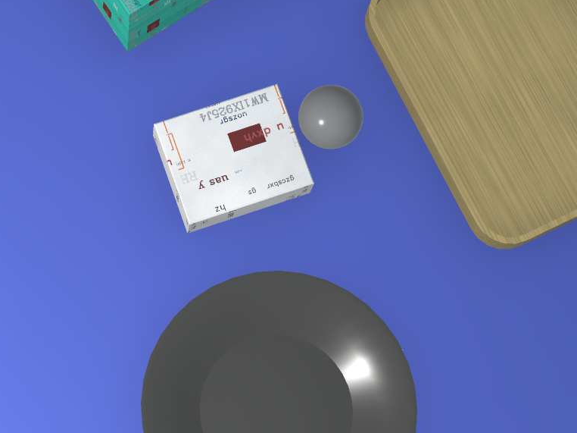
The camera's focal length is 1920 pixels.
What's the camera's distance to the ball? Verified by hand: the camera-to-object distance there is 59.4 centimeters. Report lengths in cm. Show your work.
Distance: about 59.4 cm (given)
So the depth is 59.4 cm.
